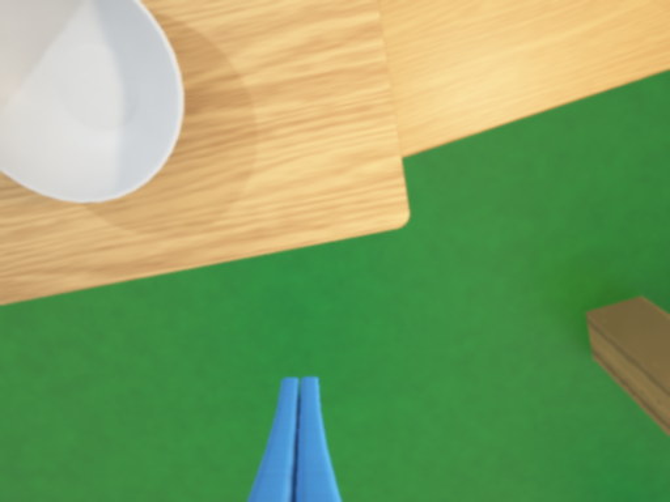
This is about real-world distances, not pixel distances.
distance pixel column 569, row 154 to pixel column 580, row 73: 40.4 inches
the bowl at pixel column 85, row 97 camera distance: 17.3 inches
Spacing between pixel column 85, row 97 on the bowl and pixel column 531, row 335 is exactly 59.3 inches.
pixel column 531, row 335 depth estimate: 61.5 inches
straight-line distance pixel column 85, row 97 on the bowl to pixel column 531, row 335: 59.3 inches
